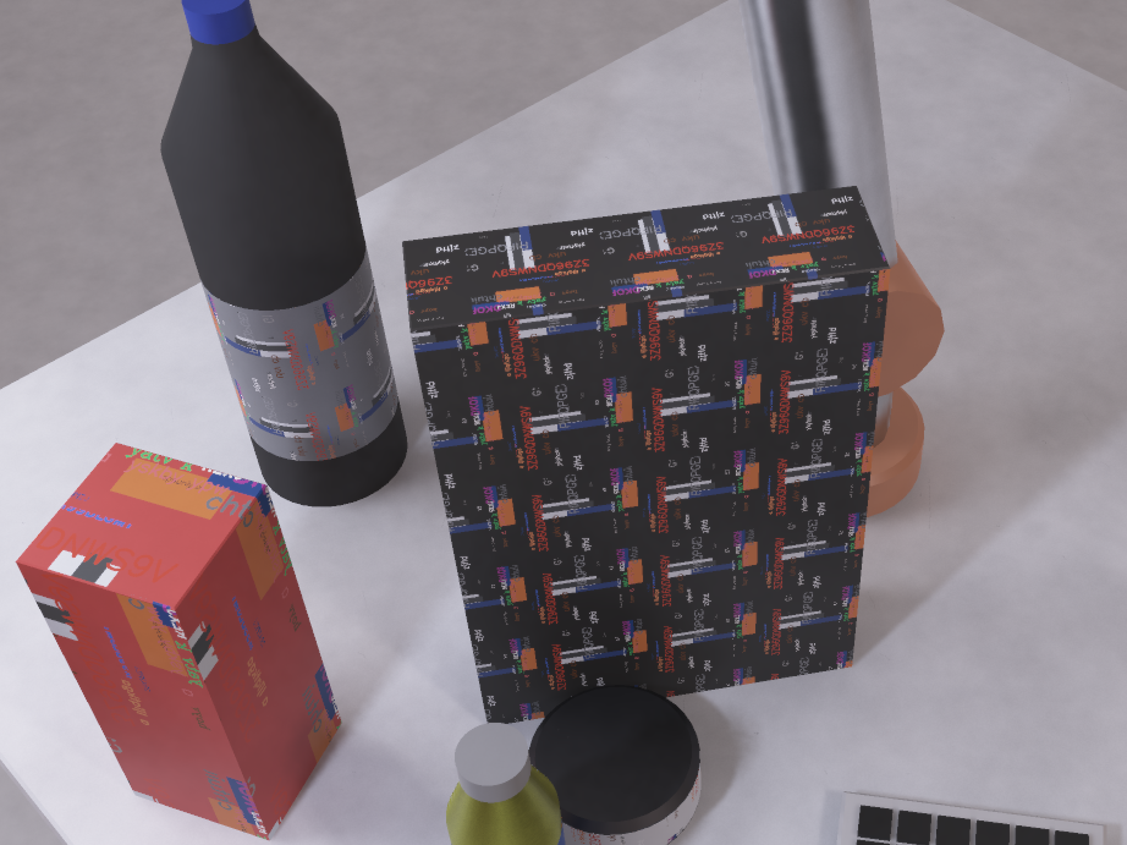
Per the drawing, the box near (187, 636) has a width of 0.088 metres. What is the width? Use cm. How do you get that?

Actual size = 8.8 cm (your figure)
There's nothing to calculate: the width is 8.8 cm.
